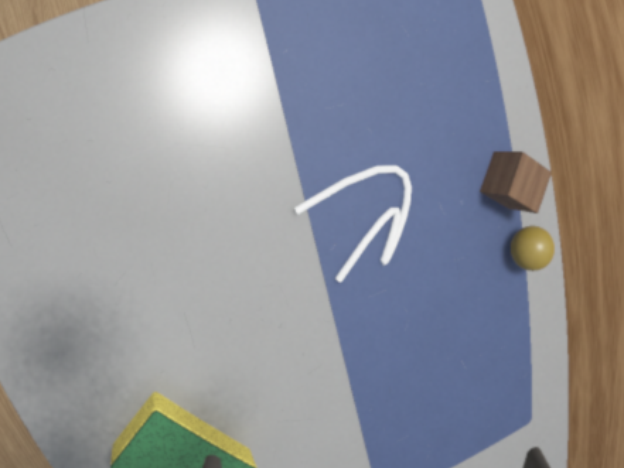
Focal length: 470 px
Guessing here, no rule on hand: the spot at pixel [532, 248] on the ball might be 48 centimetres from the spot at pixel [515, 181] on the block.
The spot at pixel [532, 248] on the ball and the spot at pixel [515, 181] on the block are 7 centimetres apart.
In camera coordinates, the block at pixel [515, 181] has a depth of 36 centimetres.
